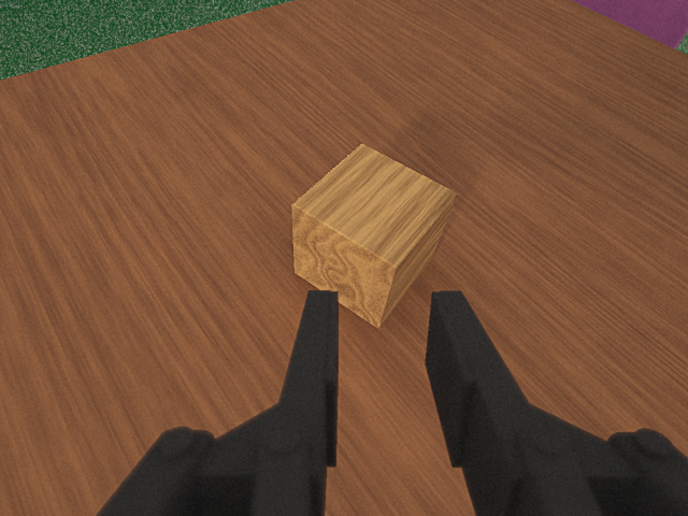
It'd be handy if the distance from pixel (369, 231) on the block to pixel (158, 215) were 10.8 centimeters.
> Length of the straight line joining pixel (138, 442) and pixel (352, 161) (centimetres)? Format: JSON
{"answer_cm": 17.2}
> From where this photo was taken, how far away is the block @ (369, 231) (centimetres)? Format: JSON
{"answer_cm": 20.3}
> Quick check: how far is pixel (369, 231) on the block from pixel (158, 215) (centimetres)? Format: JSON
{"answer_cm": 15.3}
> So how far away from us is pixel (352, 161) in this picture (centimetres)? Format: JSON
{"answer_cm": 23.1}
